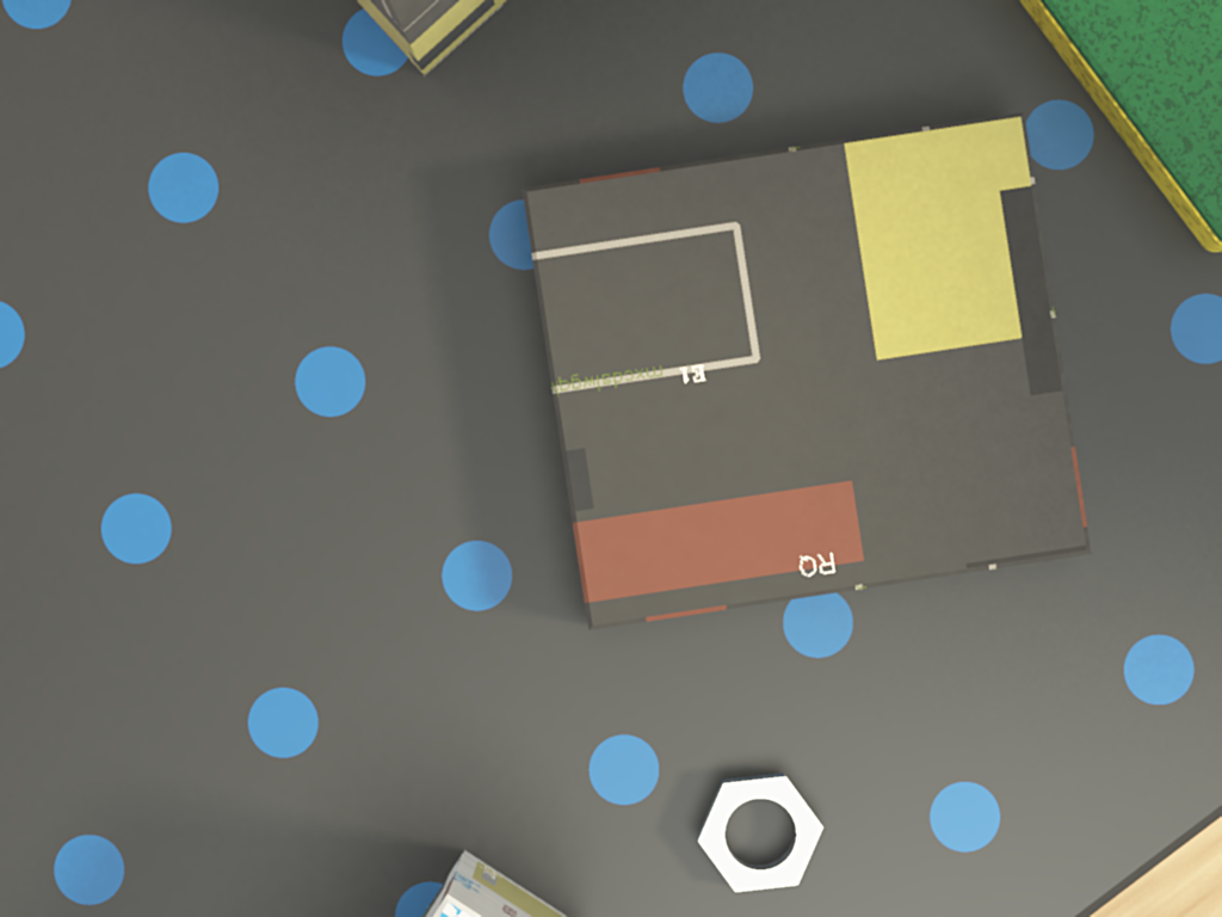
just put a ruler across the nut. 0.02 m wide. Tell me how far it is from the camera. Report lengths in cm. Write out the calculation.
True size ≈ 2.0 cm (your figure)
Opposite edges: (716, 864), (803, 800)
Size in the image = √((803 - 716)² + (864 - 800)²) = 108 px
Focal length ≈ 4240 px
Distance from the camera = focal length · true size / size in the image = 4240 · 2.0 / 108 = 78.5 cm
